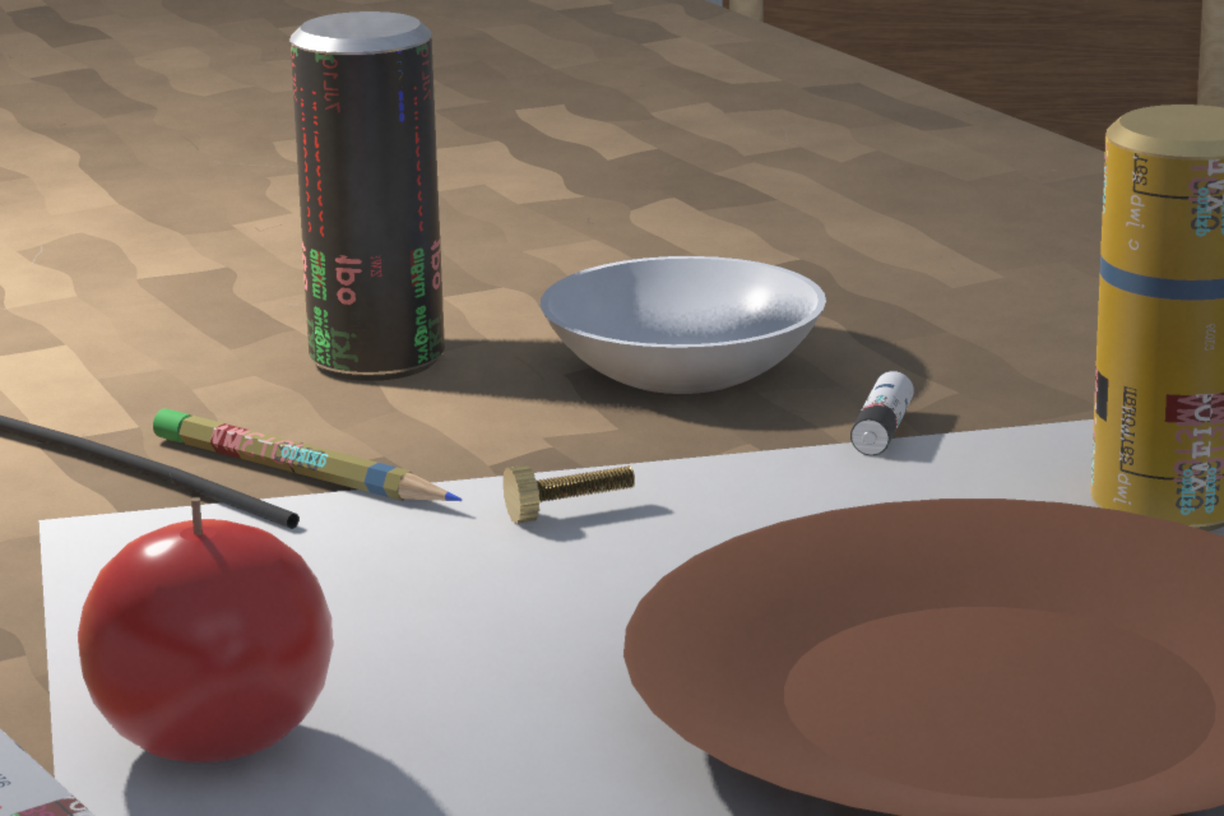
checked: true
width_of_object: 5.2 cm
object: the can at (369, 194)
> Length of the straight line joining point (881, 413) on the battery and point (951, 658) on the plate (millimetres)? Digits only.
180
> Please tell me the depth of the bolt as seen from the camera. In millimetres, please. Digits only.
960
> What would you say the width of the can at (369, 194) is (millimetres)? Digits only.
52
